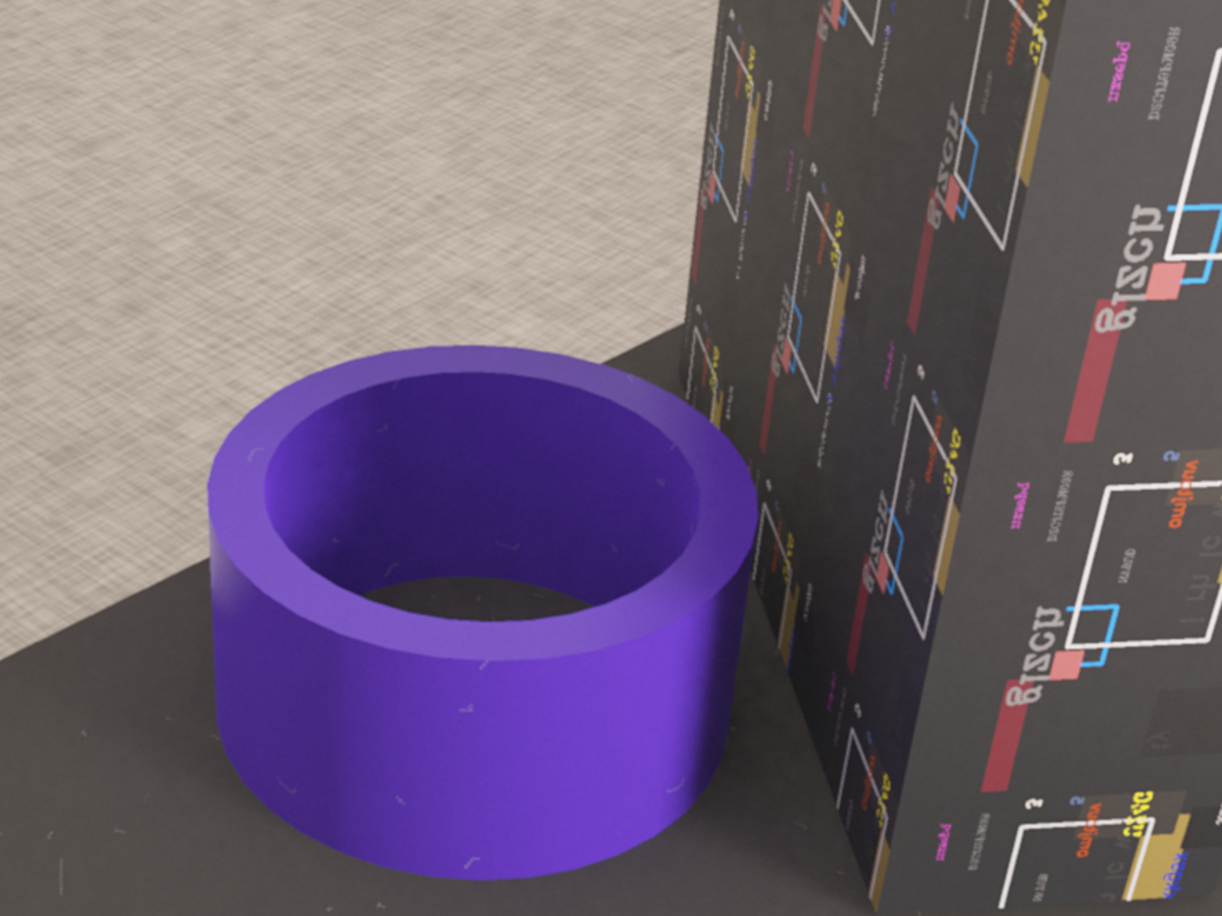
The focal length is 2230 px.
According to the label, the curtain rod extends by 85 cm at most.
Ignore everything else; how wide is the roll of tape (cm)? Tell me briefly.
Around 9 cm across.
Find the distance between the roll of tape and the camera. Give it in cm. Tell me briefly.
35.6 cm or so.
